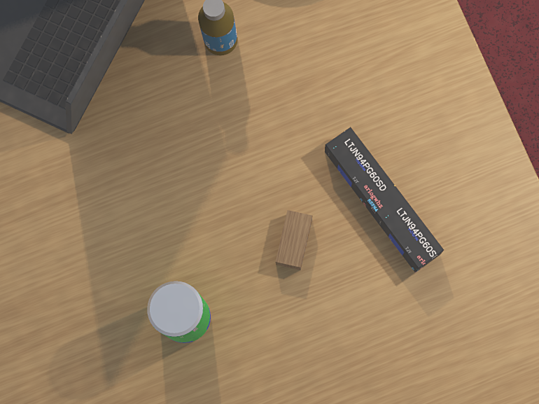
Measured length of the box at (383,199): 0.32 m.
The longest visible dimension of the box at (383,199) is 0.32 m.
